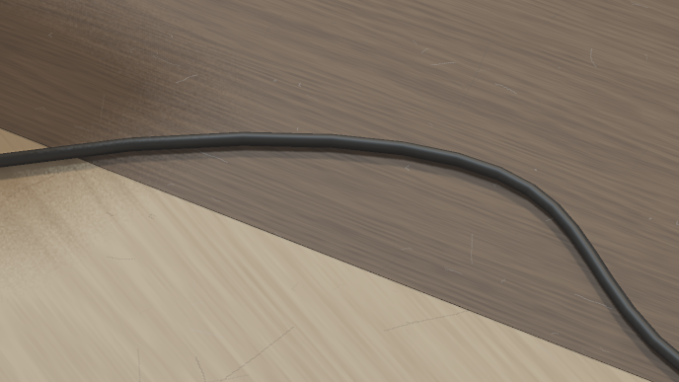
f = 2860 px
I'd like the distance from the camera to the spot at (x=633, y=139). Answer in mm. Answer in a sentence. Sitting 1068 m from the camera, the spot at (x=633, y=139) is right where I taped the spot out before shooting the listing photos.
1068 m can't be right. It looks like about 1068 millimeters.
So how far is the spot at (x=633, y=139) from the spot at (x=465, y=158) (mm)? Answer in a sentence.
I get 65 millimeters.
